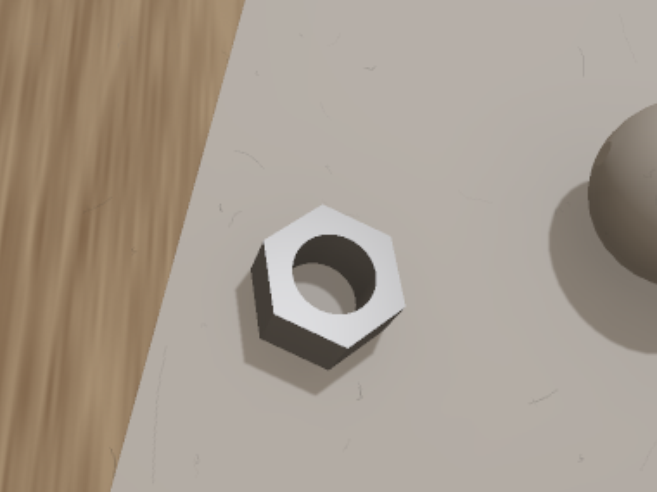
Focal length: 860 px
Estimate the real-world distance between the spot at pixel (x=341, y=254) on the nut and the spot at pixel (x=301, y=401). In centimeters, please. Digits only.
3.8
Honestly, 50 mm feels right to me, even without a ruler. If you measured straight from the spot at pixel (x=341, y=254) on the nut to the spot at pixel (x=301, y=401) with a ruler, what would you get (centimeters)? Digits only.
3.8
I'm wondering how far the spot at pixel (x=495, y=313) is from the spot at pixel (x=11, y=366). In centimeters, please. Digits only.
12.2
